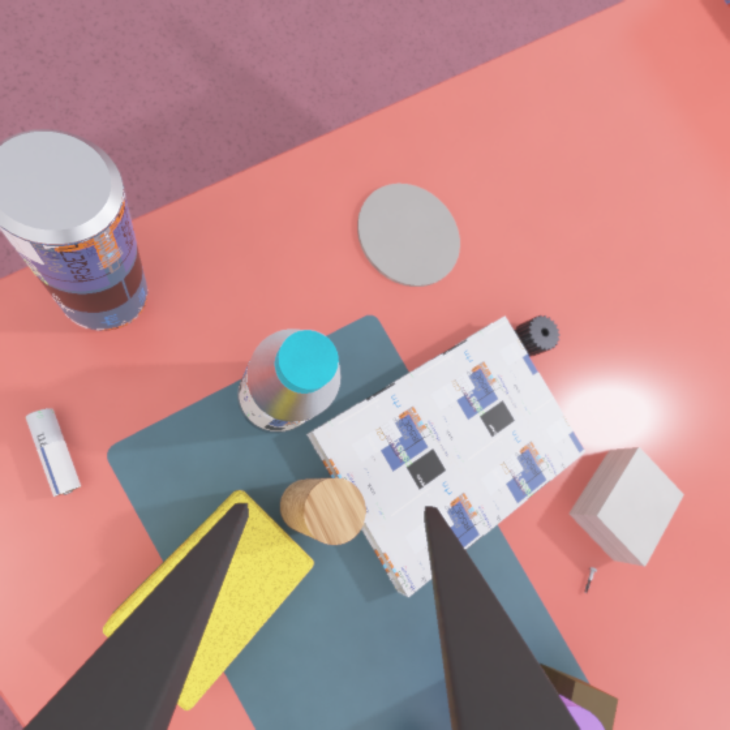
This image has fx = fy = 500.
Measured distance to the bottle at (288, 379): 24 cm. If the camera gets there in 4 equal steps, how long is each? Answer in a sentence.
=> Going by the figure you gave, it's 6 cm.
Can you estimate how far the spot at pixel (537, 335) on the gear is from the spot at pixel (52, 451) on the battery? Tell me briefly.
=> Straight line: 34.8 cm.
